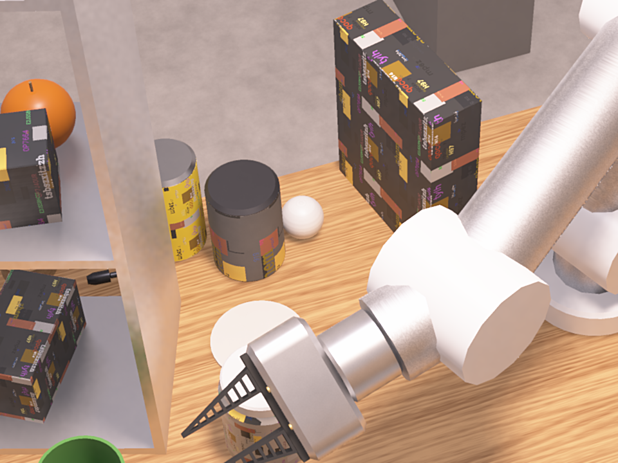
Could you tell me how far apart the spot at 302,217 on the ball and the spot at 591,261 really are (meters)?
0.31 m

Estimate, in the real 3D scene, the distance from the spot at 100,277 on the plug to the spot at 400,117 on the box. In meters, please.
0.35 m

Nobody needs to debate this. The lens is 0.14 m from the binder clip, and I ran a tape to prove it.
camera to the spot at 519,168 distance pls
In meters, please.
1.28 m

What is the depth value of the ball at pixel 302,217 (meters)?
1.62 m

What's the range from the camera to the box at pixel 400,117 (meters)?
1.51 m

